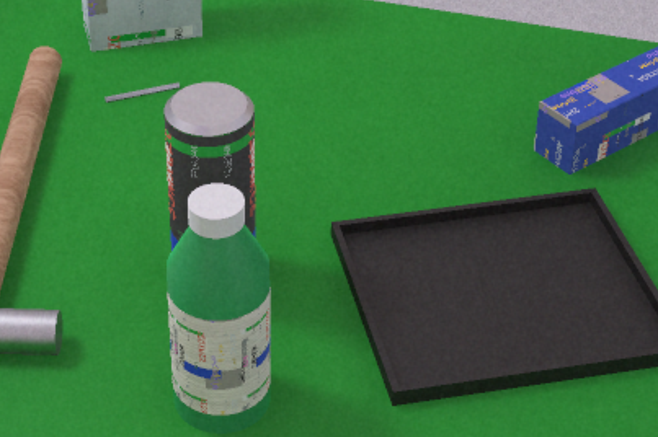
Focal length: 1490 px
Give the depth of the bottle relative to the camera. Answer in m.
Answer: 0.789
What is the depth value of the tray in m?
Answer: 0.926
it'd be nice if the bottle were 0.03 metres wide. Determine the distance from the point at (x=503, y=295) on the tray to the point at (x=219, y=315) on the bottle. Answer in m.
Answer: 0.223
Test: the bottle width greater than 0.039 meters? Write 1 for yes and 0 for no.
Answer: 1
